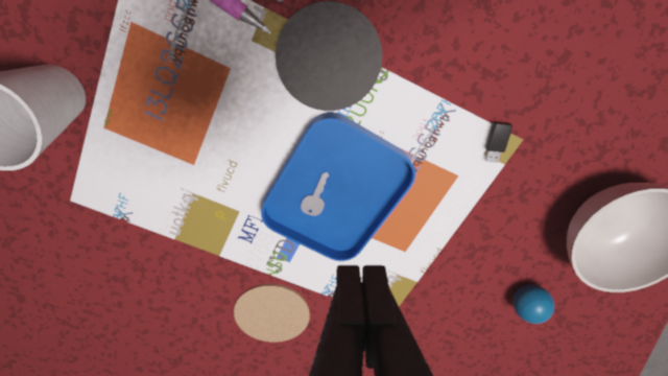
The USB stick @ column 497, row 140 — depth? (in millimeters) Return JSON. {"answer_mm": 409}
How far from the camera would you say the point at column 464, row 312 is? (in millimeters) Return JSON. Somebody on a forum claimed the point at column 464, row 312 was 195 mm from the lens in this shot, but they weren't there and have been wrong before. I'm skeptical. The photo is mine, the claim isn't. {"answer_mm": 527}
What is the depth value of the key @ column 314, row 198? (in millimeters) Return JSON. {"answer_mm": 442}
